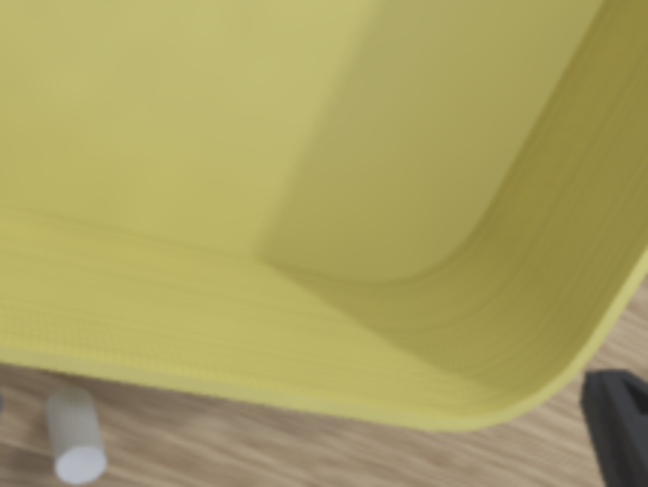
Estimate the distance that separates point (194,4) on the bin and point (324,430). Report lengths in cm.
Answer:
17.8 centimeters
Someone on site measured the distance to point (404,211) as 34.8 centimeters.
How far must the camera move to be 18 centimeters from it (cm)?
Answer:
16.8 centimeters
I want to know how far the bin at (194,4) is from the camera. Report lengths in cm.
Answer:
28.9 centimeters
